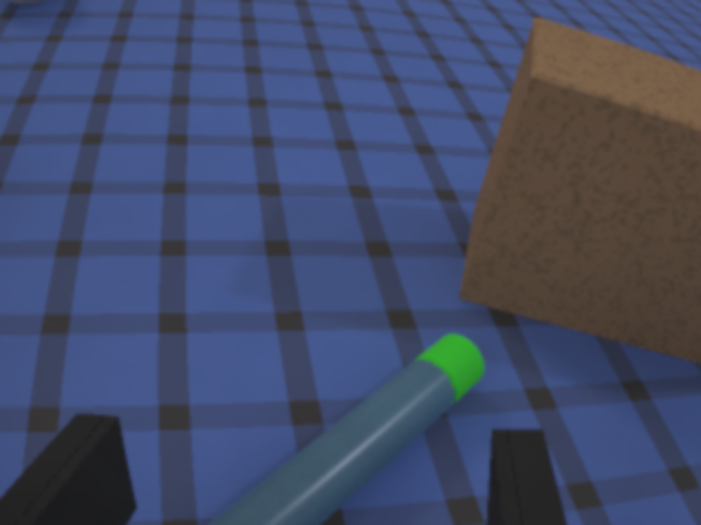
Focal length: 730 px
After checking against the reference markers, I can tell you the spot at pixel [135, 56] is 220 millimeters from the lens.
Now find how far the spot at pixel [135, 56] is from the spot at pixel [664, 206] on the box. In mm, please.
A straight line from the spot at pixel [664, 206] on the box to the spot at pixel [135, 56] would be 166 millimeters long.
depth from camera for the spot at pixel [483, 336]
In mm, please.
The spot at pixel [483, 336] sits 144 millimeters from the camera.
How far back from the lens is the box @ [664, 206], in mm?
The distance from the camera to the box @ [664, 206] is 127 millimeters.
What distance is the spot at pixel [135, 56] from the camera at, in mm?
Along the camera's viewing axis, the spot at pixel [135, 56] is 220 millimeters out.
